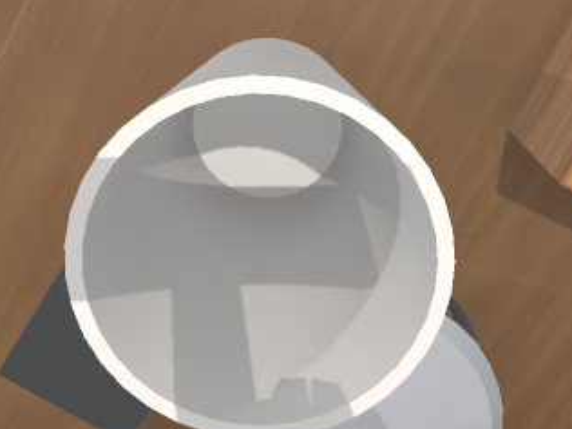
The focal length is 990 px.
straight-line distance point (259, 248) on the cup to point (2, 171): 8 cm.
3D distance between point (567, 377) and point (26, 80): 19 cm.
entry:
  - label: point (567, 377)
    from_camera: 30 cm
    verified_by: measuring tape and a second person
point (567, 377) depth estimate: 30 cm.
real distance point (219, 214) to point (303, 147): 3 cm.
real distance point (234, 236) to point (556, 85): 9 cm.
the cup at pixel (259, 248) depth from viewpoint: 25 cm.
